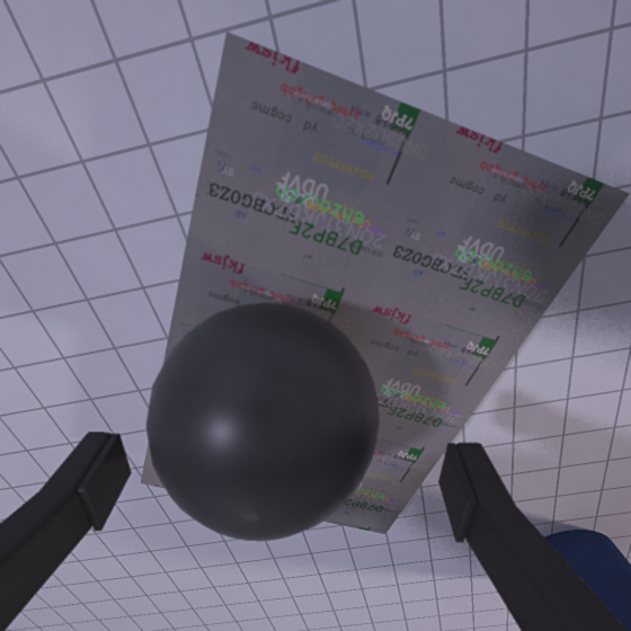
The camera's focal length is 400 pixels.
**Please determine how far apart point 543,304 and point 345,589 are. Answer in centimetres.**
22.2 cm

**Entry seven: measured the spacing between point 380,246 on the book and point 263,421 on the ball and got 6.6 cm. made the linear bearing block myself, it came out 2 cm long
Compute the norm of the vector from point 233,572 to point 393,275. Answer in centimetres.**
21.8 cm

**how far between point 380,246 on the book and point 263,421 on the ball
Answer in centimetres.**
6.6 cm

